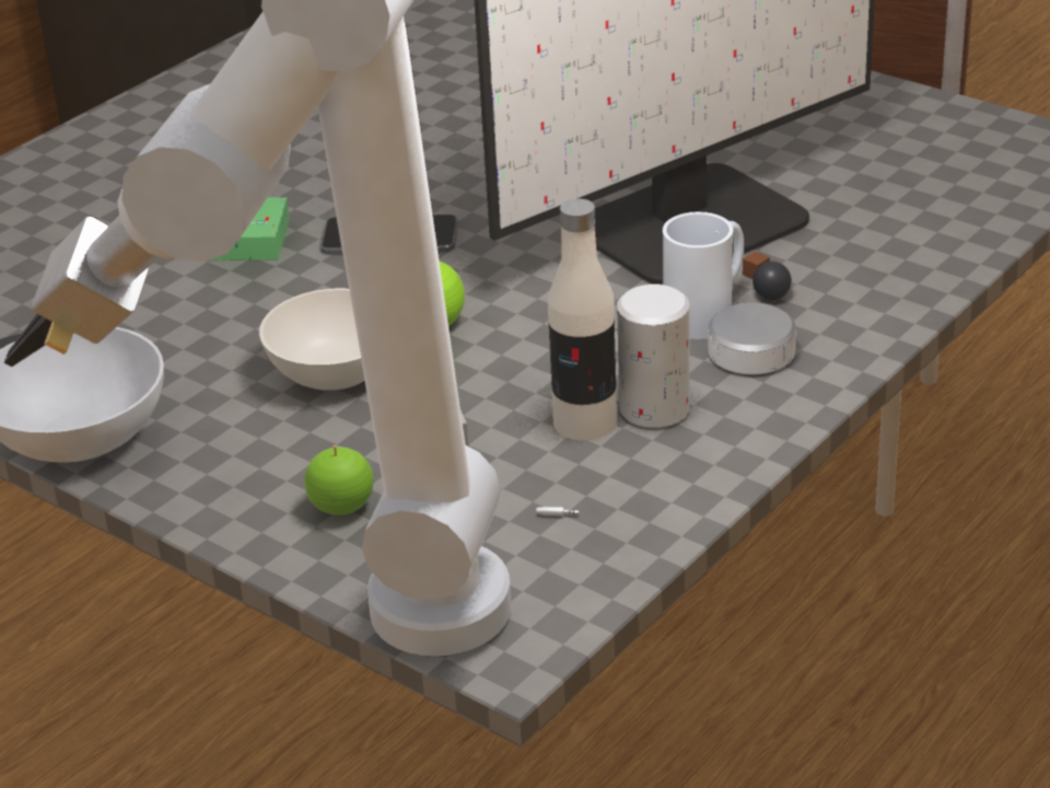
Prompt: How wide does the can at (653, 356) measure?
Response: 6 cm.

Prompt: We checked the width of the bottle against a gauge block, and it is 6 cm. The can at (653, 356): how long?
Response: 13 cm.

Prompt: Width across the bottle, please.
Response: 6 cm.

